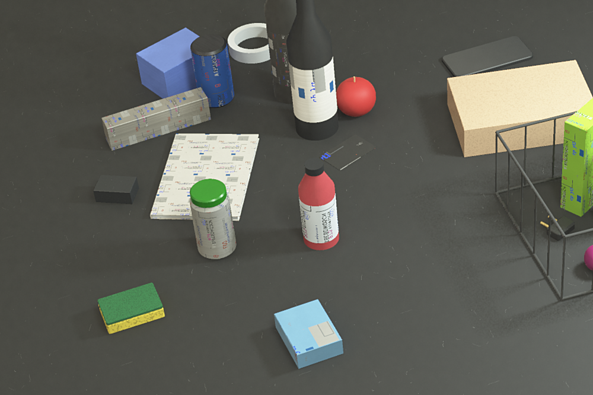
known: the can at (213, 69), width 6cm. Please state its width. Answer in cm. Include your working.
True size ≈ 6.0 cm (from the question)
There's nothing to calculate: the width is 6.0 cm.
